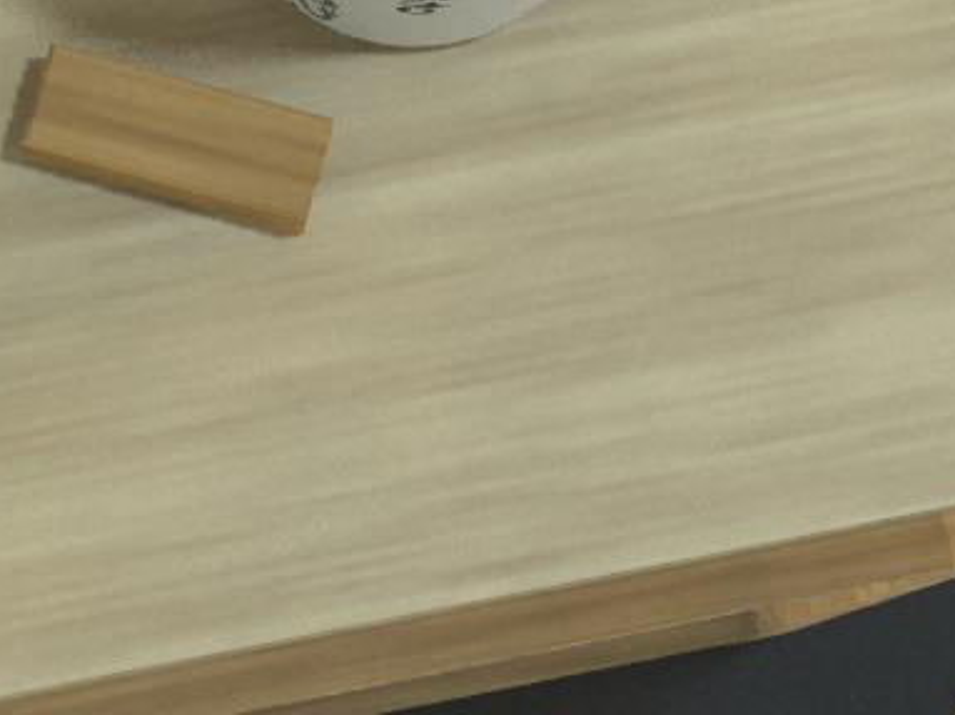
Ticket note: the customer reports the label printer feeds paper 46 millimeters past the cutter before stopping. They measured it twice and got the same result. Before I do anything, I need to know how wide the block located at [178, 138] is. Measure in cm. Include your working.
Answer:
Depth ≈ 56.0 cm
Endpoints: (161, 192), (191, 82)
Apparent span = √((191 − 161)² + (192 − 82)²) = 114 px
Focal length ≈ 3490 px
Physical span = depth × apparent span ÷ focal length = 56.0 × 114 ÷ 3490 = 1.8 cm
